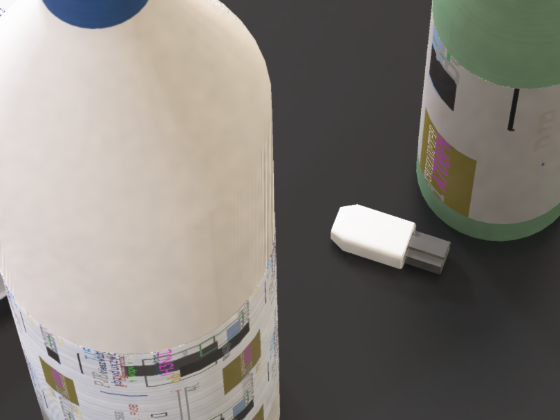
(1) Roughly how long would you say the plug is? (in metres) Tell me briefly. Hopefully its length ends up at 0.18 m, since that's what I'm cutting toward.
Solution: Around 0.046 m, longest side.
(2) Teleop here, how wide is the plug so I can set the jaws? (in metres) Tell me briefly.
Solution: I'd put it at 0.019 m.
